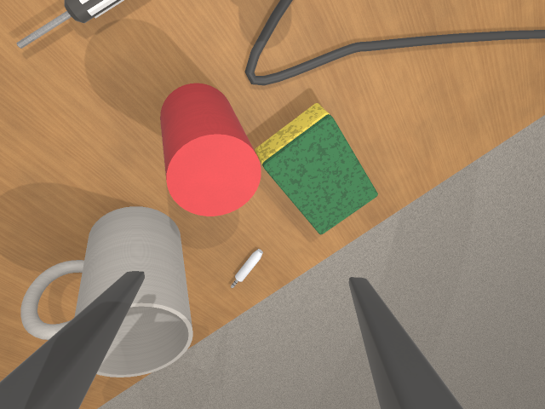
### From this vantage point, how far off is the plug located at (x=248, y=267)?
376 millimetres.

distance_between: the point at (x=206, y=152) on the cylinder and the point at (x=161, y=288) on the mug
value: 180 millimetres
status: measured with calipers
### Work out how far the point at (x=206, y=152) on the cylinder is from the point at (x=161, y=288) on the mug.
180 millimetres.

